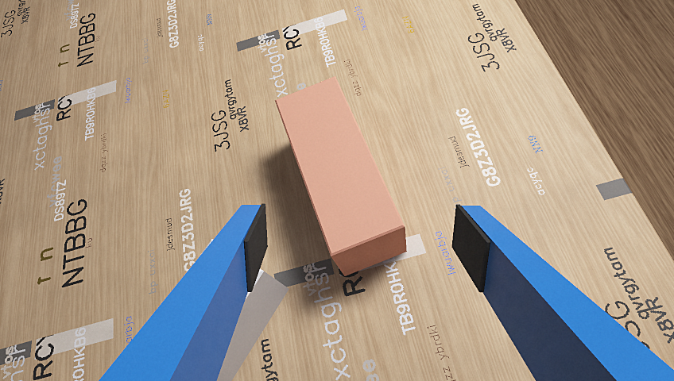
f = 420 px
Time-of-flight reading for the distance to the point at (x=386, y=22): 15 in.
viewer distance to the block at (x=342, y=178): 10.3 in
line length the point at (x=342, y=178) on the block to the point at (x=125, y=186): 8.2 in
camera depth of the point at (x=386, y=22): 15 in
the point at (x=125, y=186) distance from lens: 14 in
